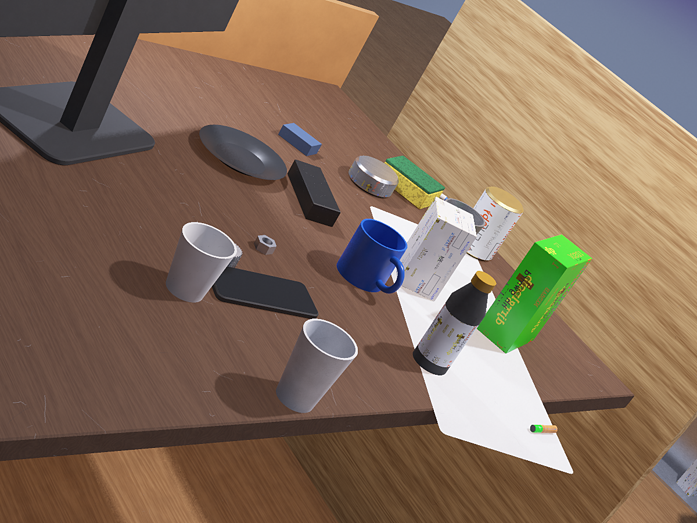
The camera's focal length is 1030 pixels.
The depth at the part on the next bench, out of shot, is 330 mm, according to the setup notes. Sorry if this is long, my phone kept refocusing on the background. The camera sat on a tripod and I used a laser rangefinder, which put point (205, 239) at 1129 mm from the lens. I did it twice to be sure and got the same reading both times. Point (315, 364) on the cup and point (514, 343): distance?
452 mm
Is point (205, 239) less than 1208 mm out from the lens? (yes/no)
Yes
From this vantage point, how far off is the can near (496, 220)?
1564 mm
